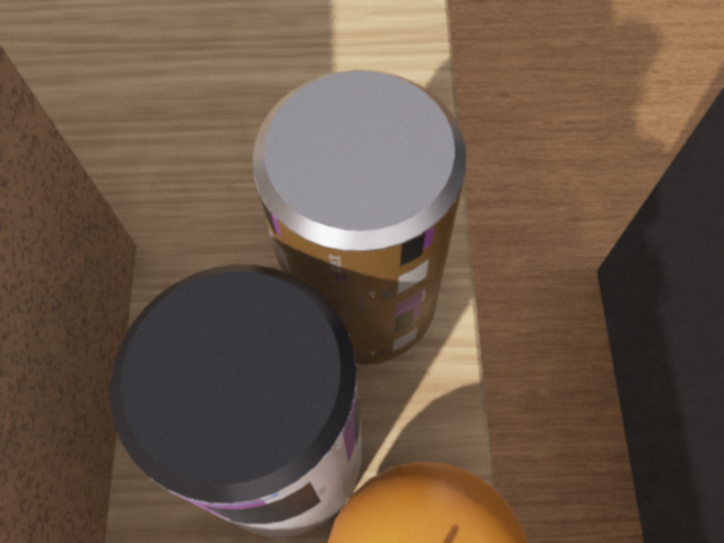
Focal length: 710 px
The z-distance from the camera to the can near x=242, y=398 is 185 mm.
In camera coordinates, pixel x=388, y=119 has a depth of 221 mm.
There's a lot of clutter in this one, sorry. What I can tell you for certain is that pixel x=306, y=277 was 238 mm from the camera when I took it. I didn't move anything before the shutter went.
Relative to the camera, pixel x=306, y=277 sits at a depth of 238 mm.
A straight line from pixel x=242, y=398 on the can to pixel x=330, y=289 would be 62 mm long.
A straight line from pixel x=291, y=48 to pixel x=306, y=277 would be 196 mm long.
